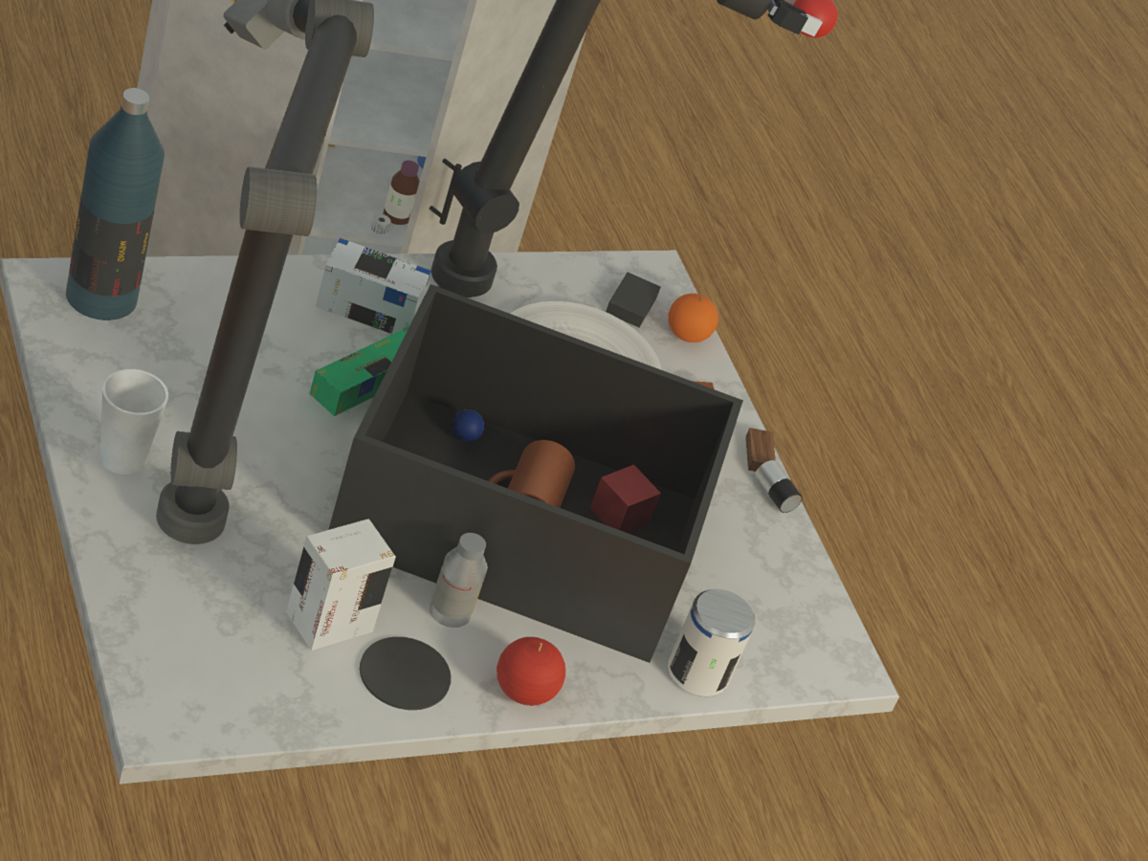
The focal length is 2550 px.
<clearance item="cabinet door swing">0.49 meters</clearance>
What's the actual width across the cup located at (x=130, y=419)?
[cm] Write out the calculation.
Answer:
Distance from the camera ~ 288.3 cm
Endpoints: (102, 420), (159, 423)
Size in pixels = sqrt((159 - 102)**2 + (423 - 420)**2) = 57 px
Actual size = distance from the camera * size in pixels / focal length = 288.3 * 57 / 2550 = 6.4 cm
